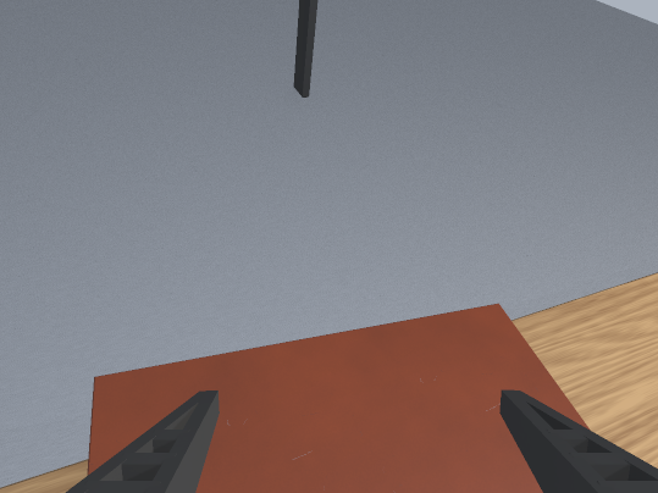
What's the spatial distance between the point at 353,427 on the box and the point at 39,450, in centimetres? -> 102 cm
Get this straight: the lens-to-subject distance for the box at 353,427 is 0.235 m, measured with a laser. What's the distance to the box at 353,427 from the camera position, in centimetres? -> 23.5 cm
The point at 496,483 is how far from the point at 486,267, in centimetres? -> 139.3 cm
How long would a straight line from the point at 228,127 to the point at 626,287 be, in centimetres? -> 180.4 cm
